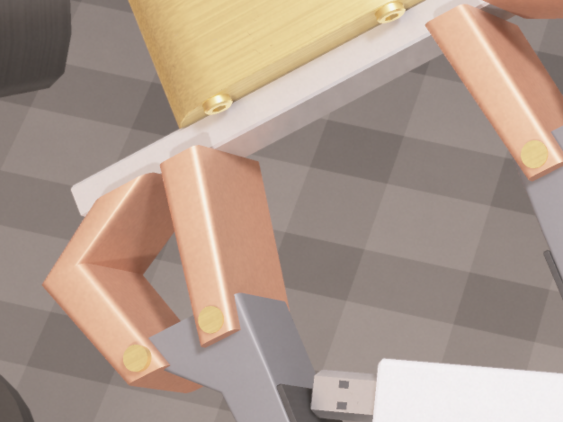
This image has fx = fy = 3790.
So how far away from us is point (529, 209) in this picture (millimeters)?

approx. 1151mm

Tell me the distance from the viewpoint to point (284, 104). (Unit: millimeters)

approx. 633mm

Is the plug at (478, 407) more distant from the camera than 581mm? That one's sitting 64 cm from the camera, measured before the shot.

yes

